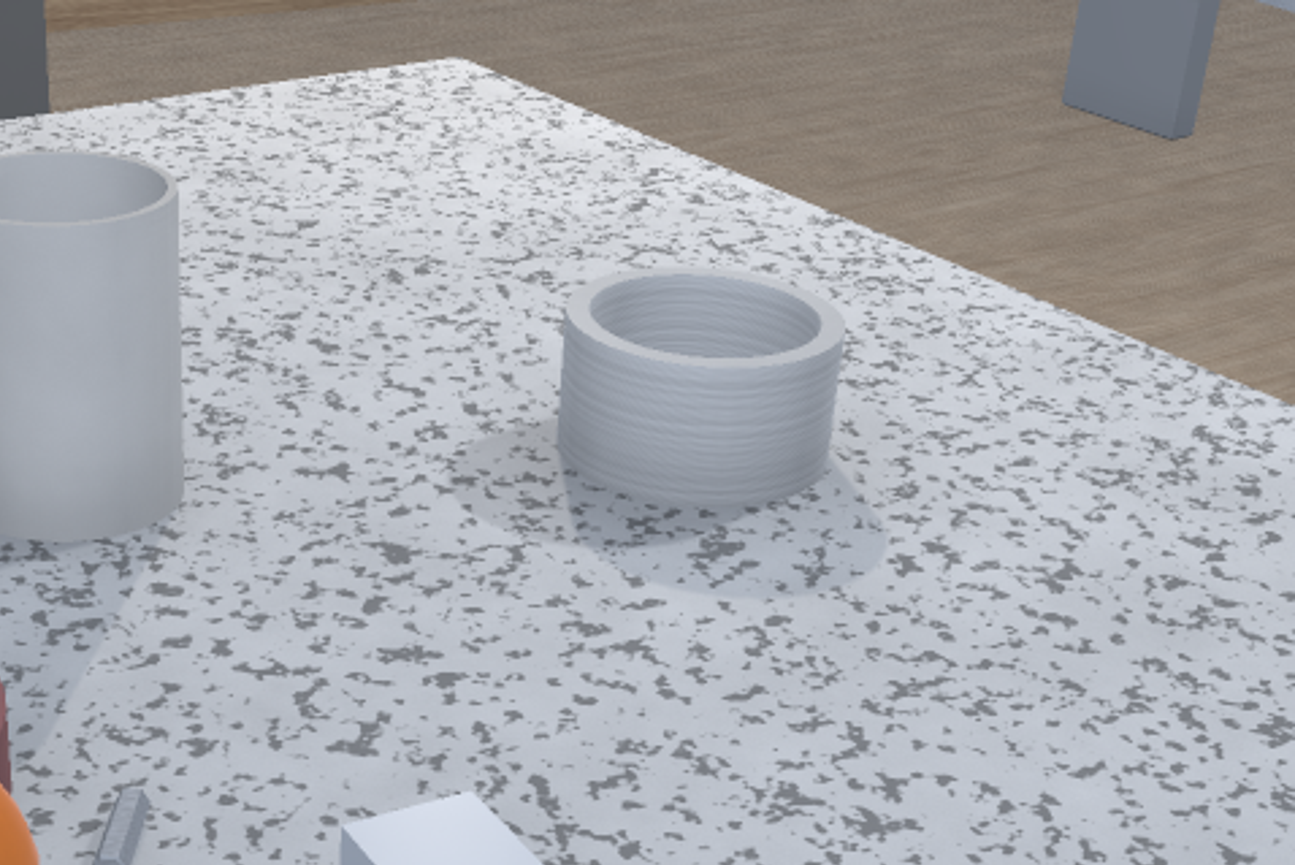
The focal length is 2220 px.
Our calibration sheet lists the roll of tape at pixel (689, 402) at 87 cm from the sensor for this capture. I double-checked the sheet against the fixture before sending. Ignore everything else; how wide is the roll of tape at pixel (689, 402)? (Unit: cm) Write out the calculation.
Depth ≈ 87.0 cm, as given
Endpoints: (563, 375), (833, 398)
Span in pixels = sqrt((833 - 563)^2 + (398 - 375)^2) = 271 px
Real span = depth * span in pixels / focal length = 87.0 * 271 / 2220 = 10.6 cm
